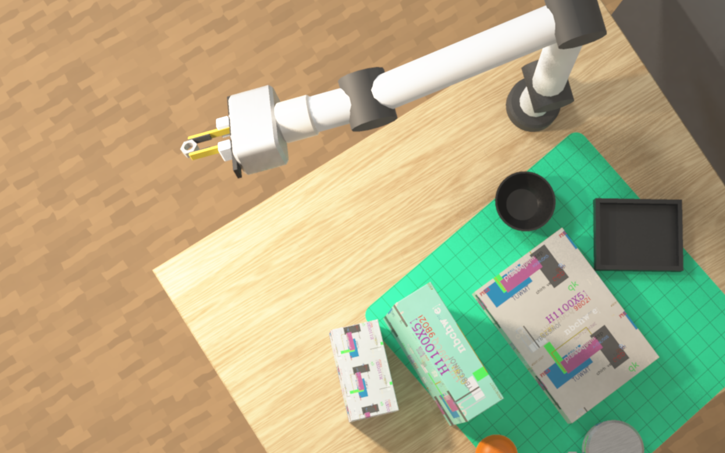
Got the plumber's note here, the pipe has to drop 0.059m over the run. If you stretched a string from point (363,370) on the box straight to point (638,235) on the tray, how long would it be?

About 0.5m.

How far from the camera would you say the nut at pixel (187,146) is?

About 2.1m.

